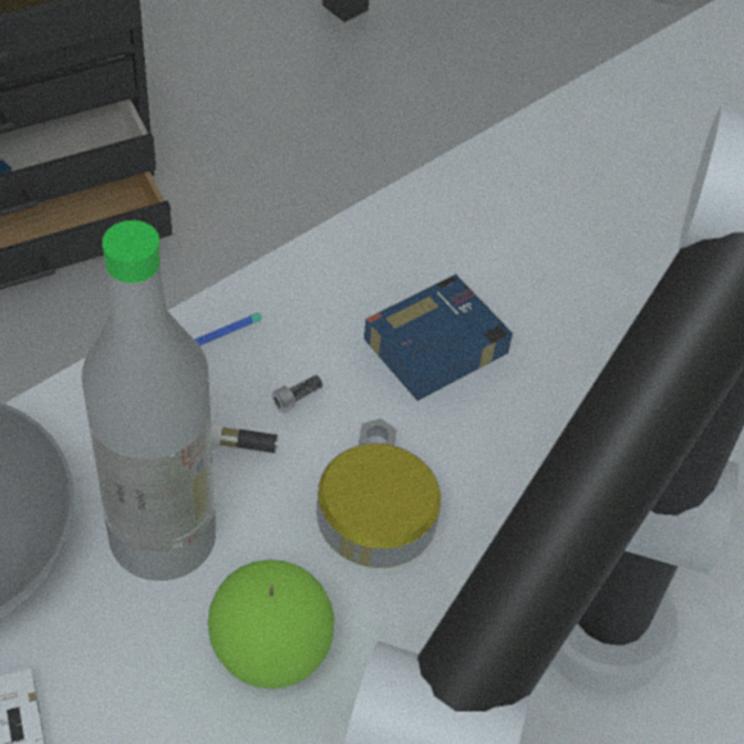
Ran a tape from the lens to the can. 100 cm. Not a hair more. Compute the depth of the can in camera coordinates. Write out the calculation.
Depth = 100.0 cm, as given
Answer: 100.0 cm
